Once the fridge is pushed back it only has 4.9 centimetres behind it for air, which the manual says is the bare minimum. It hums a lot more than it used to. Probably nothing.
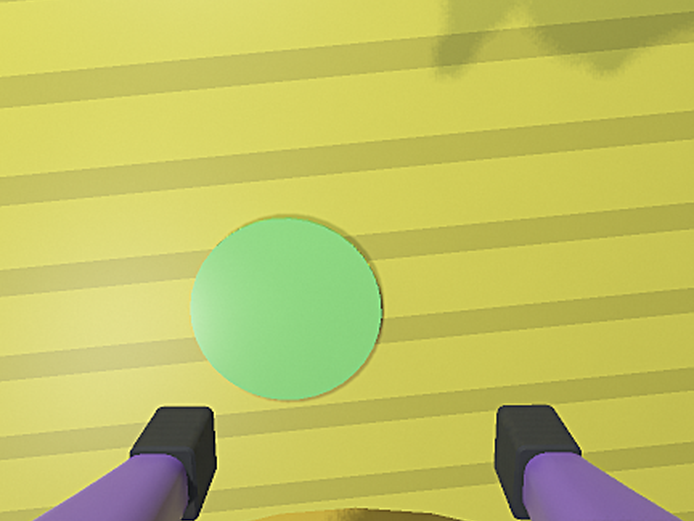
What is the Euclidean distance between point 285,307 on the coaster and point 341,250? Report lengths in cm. ~3.6 centimetres.
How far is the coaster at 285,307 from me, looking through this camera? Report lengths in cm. ~27.8 centimetres.
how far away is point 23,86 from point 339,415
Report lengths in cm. ~19.8 centimetres.
